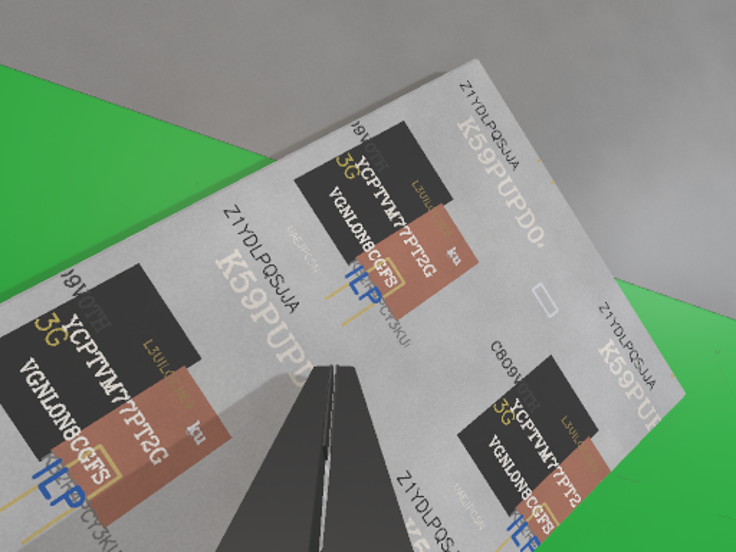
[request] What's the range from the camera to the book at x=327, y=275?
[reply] The camera sees the book at x=327, y=275 at a depth of 139 millimetres.
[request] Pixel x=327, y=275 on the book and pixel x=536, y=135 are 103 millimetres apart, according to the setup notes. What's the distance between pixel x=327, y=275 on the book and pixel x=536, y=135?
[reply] In the real scene, pixel x=327, y=275 on the book and pixel x=536, y=135 are separated by 103 millimetres, point to point.
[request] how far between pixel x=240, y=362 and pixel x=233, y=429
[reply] Taking depth into account, pixel x=240, y=362 and pixel x=233, y=429 are 17 millimetres apart.
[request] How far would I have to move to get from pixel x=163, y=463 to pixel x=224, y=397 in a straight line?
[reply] Measured point to point, pixel x=163, y=463 and pixel x=224, y=397 are 21 millimetres apart.
